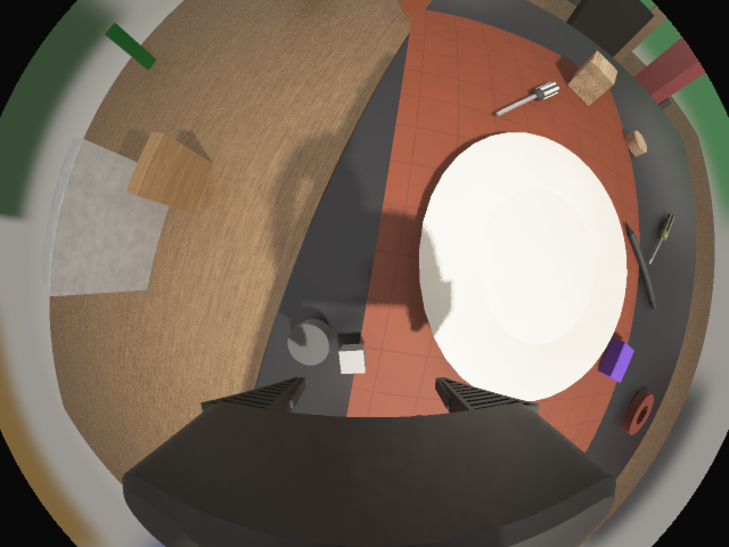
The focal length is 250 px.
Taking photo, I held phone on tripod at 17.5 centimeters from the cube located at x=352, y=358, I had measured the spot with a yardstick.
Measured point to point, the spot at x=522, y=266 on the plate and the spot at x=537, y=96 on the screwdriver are 19.4 centimeters apart.
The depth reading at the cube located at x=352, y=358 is 17.5 centimeters.
